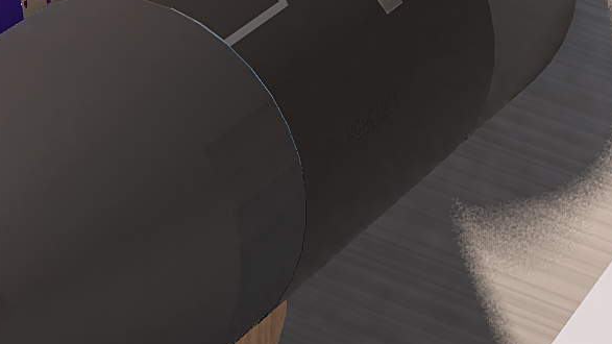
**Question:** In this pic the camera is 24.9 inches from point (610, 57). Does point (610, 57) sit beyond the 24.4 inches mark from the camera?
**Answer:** yes

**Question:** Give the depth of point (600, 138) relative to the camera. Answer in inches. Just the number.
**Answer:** 25.4

